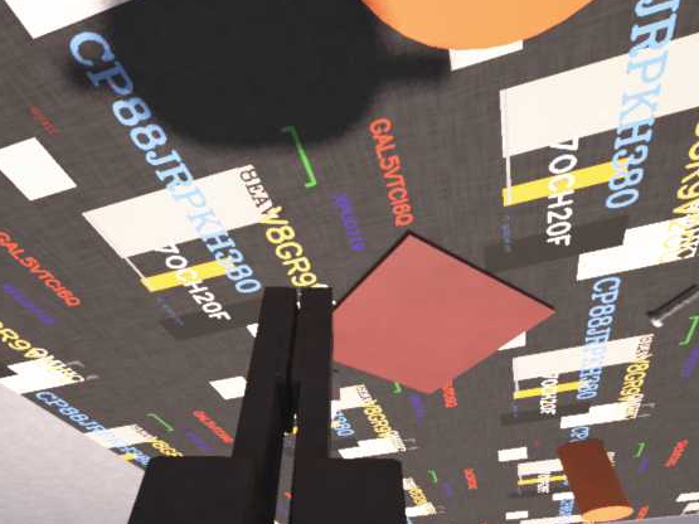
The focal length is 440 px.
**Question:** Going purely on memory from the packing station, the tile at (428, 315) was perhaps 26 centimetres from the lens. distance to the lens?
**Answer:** Around 23.3 centimetres.

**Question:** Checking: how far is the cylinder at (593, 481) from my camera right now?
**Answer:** Looks like 33.3 centimetres.

